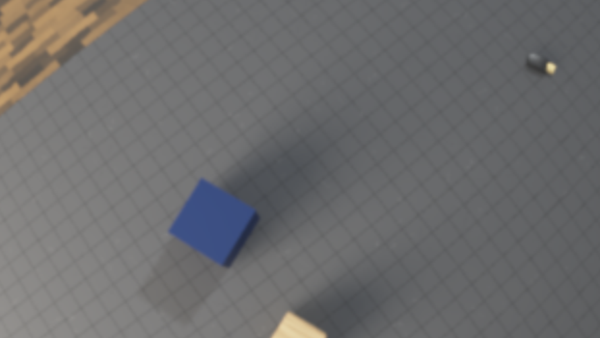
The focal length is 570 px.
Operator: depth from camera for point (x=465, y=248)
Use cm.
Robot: 44.3
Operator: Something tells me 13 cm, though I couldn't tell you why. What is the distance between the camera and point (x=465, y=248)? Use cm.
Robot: 44.3
